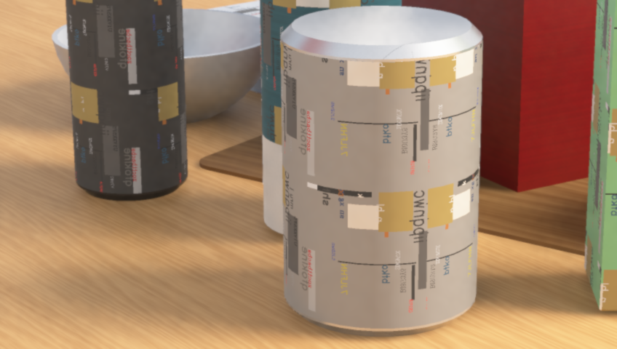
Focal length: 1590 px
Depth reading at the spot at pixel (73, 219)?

28.1 in.

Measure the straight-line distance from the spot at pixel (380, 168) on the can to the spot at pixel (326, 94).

1.3 in

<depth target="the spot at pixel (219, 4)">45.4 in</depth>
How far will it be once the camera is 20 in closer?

It works out to 25.4 in.

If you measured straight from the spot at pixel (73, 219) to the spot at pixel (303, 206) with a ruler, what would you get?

It comes to 6.6 in.

